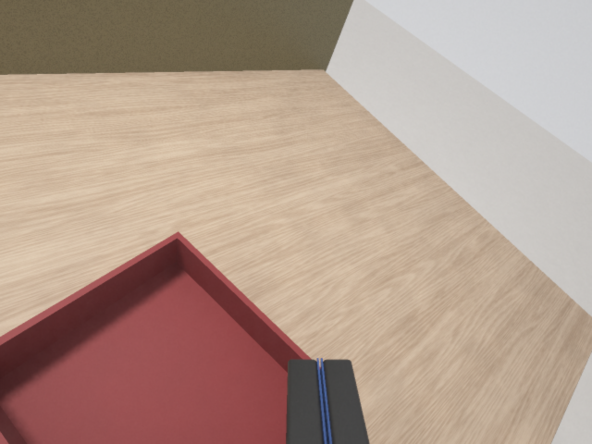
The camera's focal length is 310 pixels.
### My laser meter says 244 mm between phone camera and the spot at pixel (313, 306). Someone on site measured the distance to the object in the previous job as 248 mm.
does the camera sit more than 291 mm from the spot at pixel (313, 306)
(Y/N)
N

